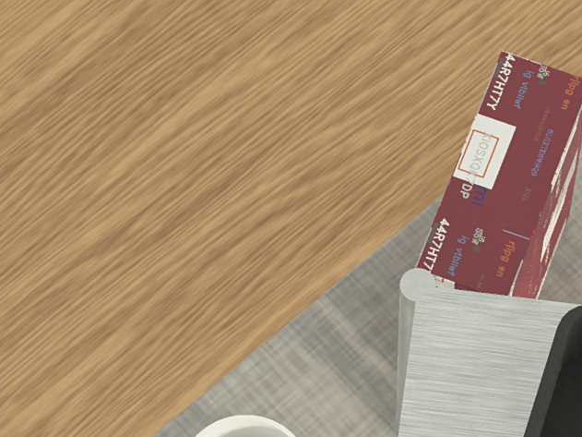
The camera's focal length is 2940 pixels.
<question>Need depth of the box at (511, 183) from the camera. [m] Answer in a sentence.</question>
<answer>The box at (511, 183) is at a depth of 1.79 metres.</answer>
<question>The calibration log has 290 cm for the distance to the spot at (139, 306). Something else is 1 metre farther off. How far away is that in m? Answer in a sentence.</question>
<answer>That comes to 3.9 metres.</answer>
